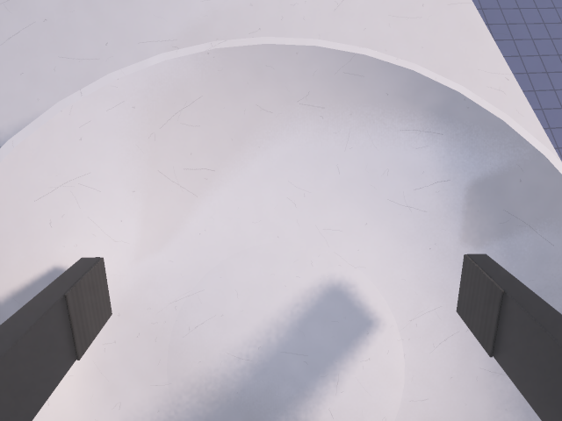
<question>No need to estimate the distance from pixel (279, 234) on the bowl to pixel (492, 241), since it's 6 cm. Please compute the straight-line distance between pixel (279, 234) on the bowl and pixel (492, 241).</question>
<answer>6 cm</answer>
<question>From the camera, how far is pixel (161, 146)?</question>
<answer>roughly 11.6 cm</answer>
